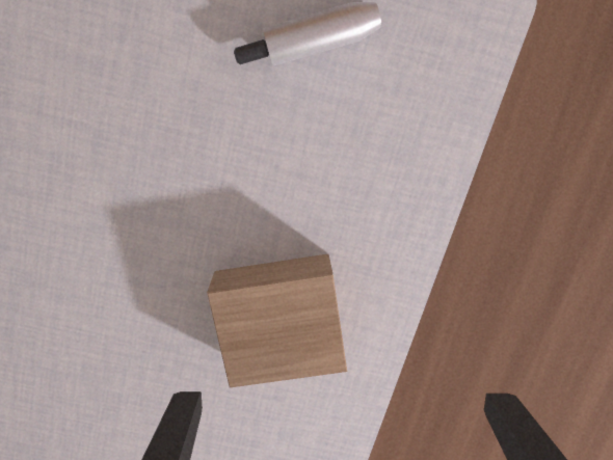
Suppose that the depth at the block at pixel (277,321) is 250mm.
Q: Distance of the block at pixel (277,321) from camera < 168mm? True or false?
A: False
